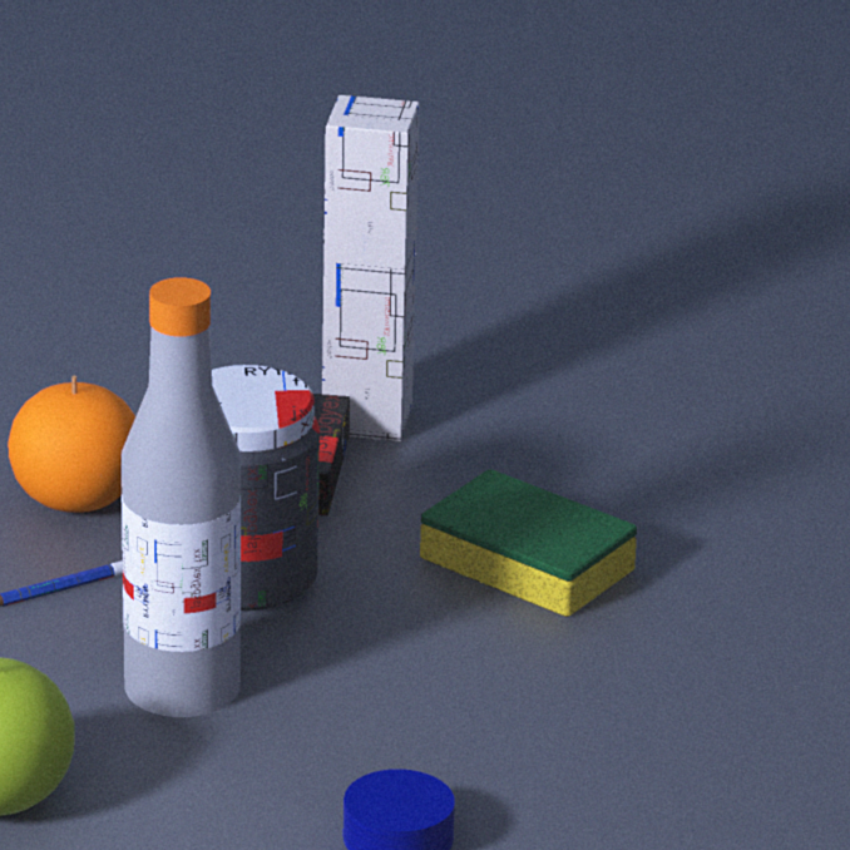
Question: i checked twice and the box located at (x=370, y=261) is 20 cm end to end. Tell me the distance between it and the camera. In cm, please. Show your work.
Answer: Actual span = 20.0 cm (as stated)
Opposite edges: (364, 437), (373, 97)
Span in pixels = √((373 − 364)² + (437 − 97)²) = 340 px
Focal length ≈ 4550 px
Distance from the camera = focal length × actual span ÷ span in pixels = 4550 × 20.0 ÷ 340 = 267.6 cm
